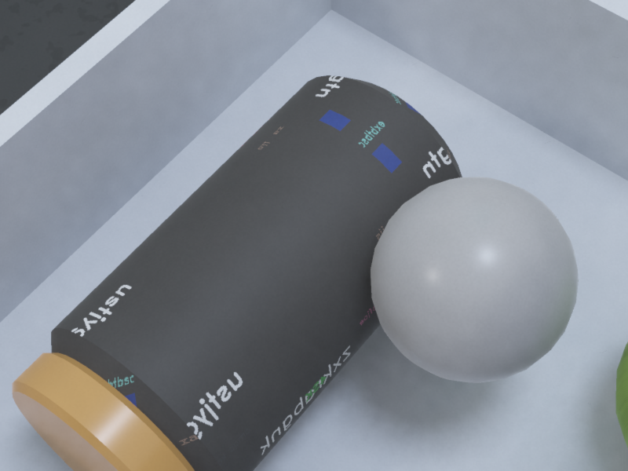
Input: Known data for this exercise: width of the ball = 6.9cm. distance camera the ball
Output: approximately 36.9cm
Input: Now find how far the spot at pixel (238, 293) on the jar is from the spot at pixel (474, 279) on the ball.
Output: approximately 8.2cm
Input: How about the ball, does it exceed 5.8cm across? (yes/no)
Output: yes
